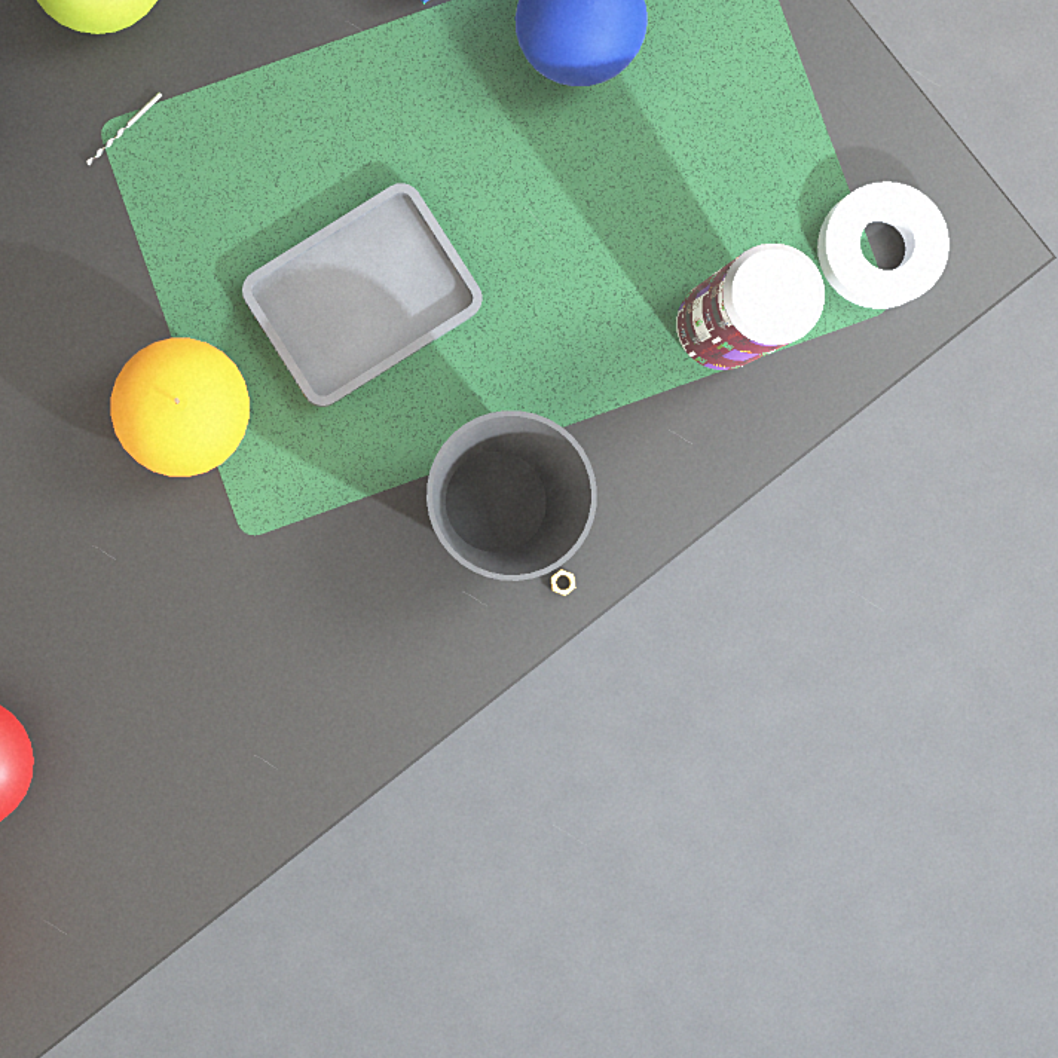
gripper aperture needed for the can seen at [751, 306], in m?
0.05
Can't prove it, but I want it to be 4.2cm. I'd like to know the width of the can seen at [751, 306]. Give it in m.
0.05
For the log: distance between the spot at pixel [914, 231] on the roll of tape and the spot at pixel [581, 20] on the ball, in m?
0.232
